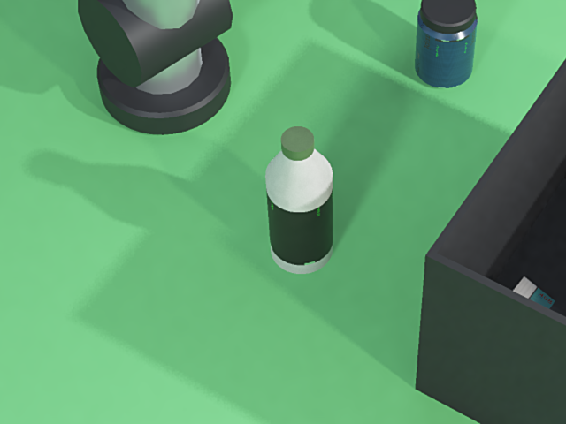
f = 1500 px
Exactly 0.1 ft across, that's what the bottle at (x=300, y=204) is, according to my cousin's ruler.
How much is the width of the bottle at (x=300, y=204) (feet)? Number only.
0.1
